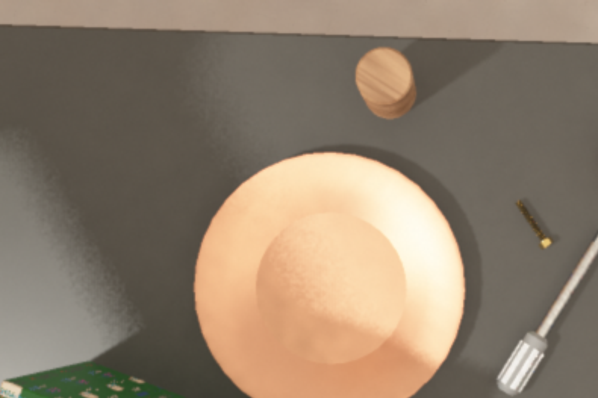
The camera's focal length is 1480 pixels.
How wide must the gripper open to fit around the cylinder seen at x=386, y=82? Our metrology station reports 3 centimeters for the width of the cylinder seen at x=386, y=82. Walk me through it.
Actual size = 3.0 cm (your figure)
No estimate is needed, so the answer is 3.0 cm.
